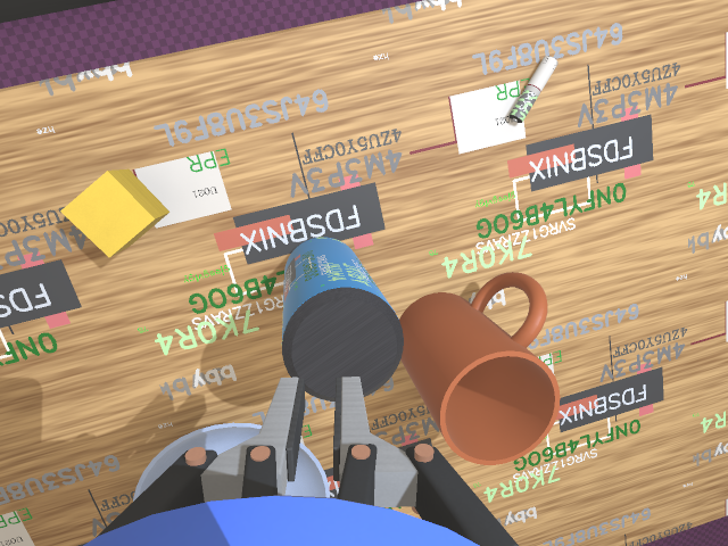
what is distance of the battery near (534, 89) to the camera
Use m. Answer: 0.3m
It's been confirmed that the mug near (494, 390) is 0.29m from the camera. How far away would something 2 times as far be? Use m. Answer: 0.58m
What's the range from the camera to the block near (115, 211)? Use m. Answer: 0.24m
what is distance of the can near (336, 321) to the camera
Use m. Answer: 0.18m
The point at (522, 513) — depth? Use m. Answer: 0.38m
